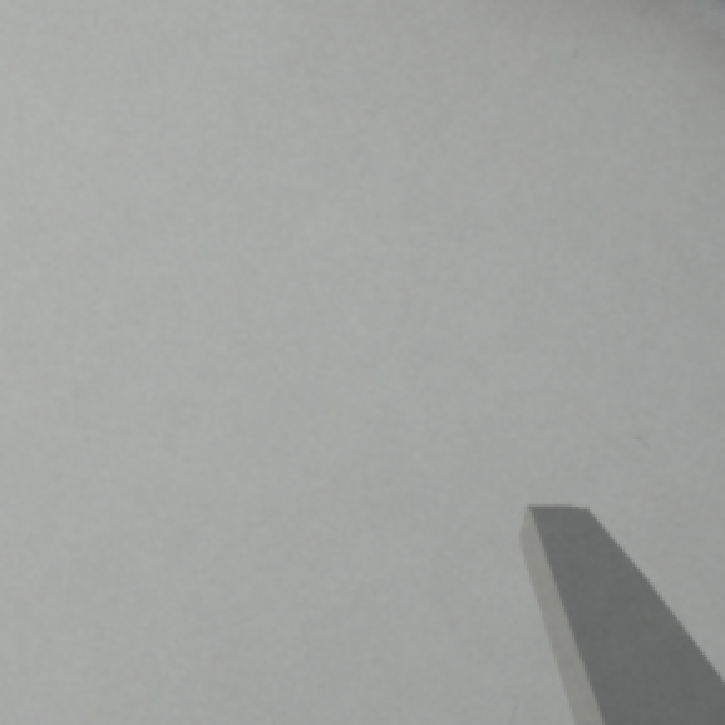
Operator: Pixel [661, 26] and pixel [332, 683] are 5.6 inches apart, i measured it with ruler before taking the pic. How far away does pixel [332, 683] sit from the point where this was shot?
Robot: The camera is 8.2 inches from pixel [332, 683].
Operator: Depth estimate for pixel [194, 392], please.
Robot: 7.4 inches from the camera.
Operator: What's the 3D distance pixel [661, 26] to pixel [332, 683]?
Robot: Straight line: 5.6 inches.
